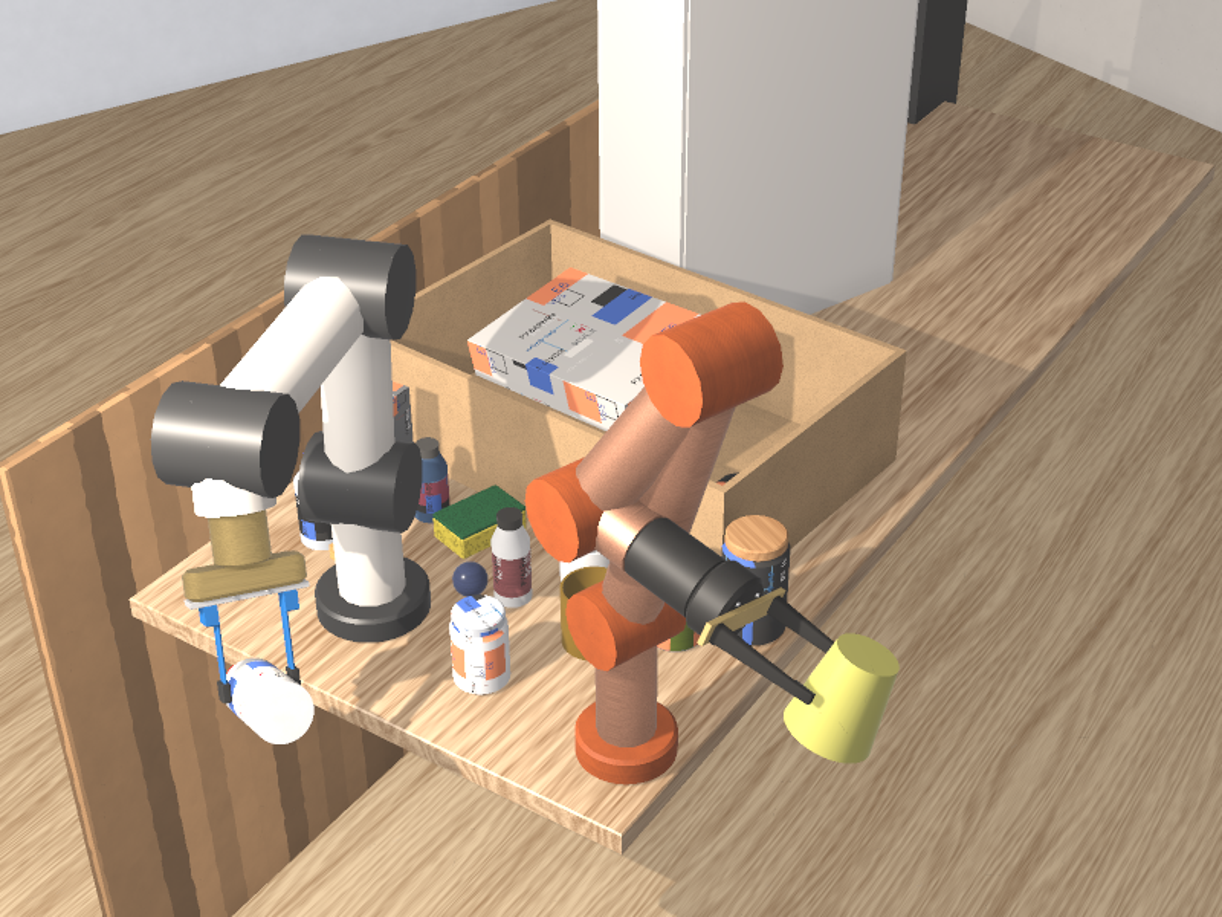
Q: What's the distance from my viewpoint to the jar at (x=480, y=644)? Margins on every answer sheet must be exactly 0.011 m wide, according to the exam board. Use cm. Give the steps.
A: Real size ≈ 6.2 cm
Edges: (450, 646), (507, 643)
Size in pixels = √((507 - 450)² + (646 - 643)²) = 57 px
Focal length ≈ 1800 px
Depth = focal length · real size / size in pixels = 1800 · 6.2 / 57 = 195.8 cm
